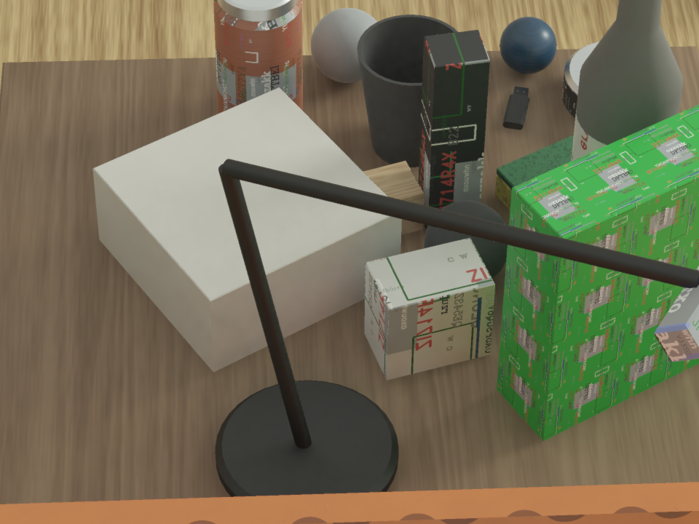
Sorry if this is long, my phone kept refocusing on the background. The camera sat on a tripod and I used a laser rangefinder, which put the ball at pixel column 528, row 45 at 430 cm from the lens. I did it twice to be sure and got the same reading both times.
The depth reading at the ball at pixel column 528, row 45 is 430 cm.
